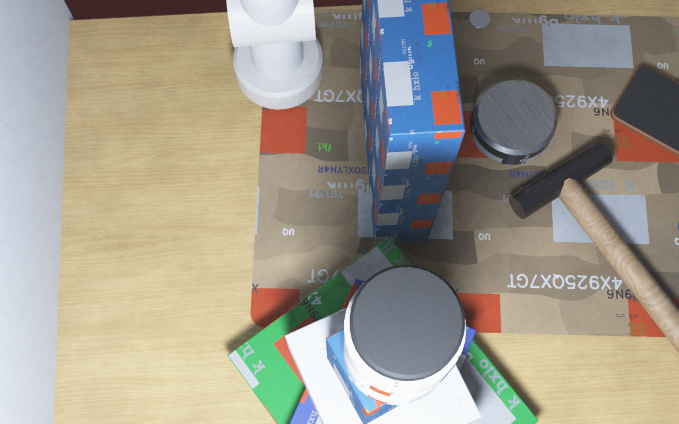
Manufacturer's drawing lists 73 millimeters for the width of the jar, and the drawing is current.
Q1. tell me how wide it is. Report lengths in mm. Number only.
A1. 73

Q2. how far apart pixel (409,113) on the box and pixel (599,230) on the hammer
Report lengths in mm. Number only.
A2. 325

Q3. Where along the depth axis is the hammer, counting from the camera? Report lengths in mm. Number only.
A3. 864

